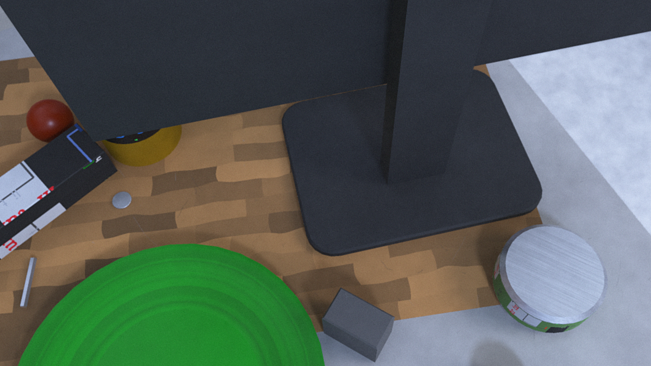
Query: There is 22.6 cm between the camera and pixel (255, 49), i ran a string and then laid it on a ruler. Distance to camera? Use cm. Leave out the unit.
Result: 22.6
